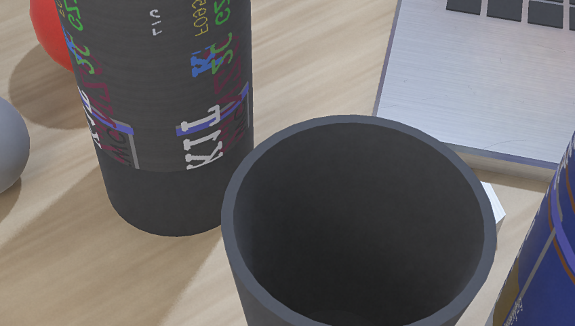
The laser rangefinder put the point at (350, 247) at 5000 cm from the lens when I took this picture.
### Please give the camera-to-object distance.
Roughly 24.7 cm. The 5000 cm figure must have the wrong number or unit.

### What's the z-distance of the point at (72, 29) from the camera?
22.5 cm

